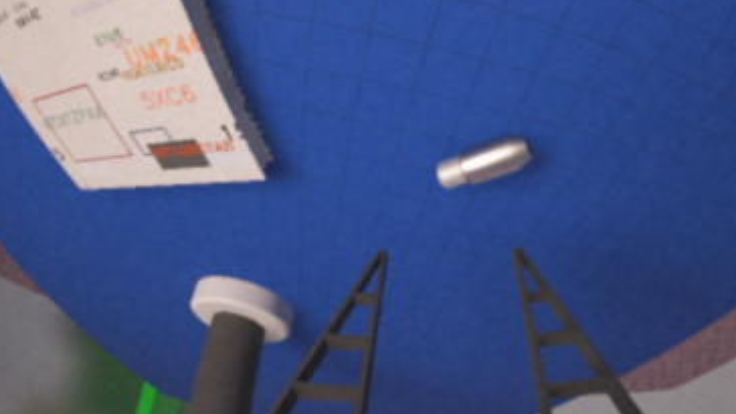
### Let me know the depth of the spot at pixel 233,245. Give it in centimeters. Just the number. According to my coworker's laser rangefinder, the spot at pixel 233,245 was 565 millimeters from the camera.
56.5

